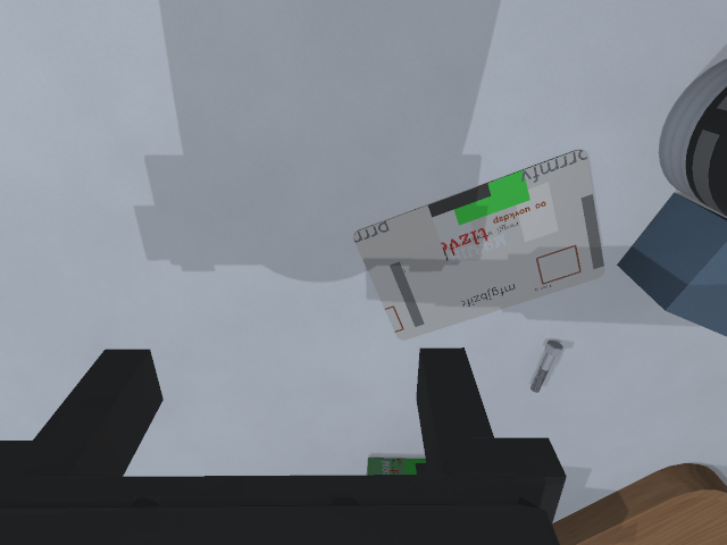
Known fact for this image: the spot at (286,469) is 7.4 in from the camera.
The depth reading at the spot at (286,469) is 7.4 in.
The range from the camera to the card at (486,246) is 5.5 in.
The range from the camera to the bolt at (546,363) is 6.2 in.
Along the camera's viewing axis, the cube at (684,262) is 4.8 in out.
